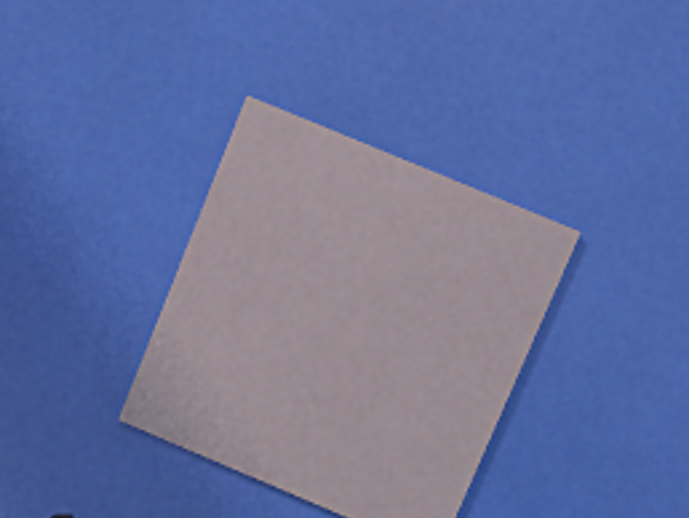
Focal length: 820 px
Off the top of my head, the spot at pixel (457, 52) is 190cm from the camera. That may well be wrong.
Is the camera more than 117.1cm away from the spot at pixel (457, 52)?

no

